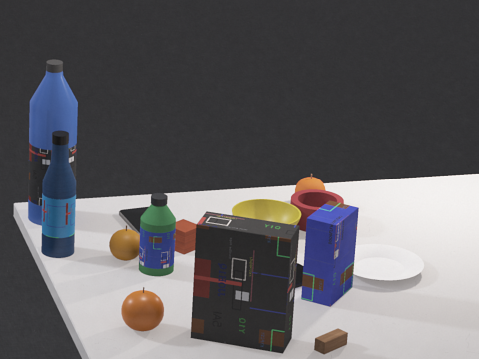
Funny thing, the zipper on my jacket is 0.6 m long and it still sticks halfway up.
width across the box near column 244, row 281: 0.17 m.
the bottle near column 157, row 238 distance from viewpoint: 3.61 m.
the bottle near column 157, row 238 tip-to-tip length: 0.15 m.
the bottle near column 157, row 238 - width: 0.06 m.
